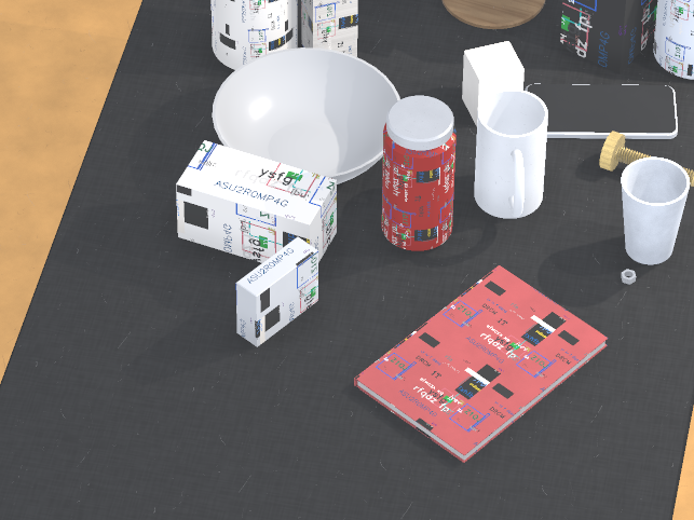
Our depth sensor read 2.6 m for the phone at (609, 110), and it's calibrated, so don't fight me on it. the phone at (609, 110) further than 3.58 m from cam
no
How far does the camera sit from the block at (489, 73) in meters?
2.57 m
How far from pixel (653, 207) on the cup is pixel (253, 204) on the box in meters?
0.28 m
